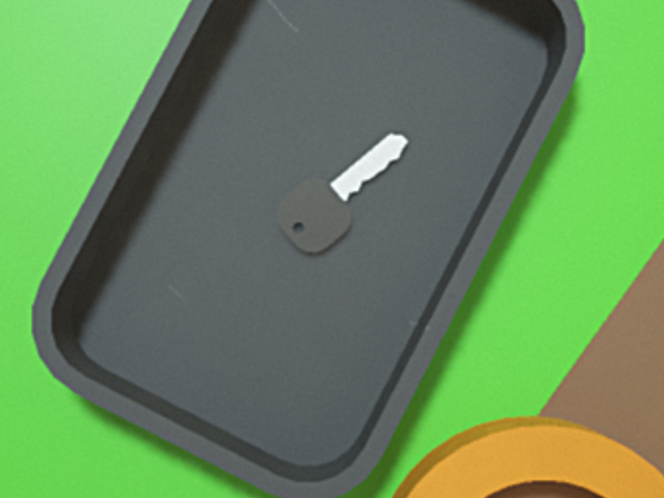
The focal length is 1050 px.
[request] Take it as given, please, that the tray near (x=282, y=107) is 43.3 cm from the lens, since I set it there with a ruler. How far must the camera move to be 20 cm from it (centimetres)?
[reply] It works out to 23.3 cm.
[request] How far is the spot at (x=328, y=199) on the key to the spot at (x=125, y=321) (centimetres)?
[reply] I get 9.7 cm.
